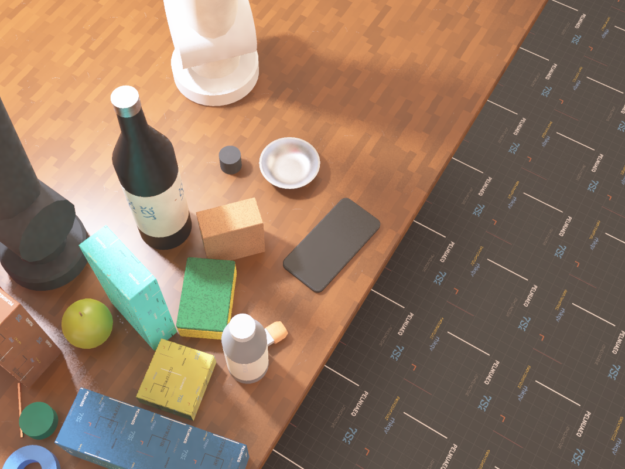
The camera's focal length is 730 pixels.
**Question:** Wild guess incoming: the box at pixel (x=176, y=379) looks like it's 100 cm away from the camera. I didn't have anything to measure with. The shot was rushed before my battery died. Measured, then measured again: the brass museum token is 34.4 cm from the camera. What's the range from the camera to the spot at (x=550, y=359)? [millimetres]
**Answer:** 1632

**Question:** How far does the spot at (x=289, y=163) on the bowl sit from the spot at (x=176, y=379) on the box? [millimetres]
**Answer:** 369

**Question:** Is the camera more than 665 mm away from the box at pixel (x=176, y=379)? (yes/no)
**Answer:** yes

